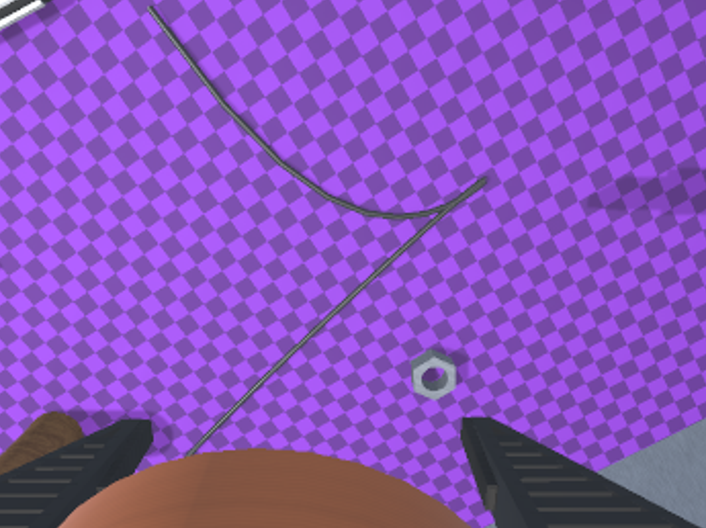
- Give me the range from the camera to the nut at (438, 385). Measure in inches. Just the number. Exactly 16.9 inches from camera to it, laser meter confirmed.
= 16.9
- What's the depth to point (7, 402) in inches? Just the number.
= 17
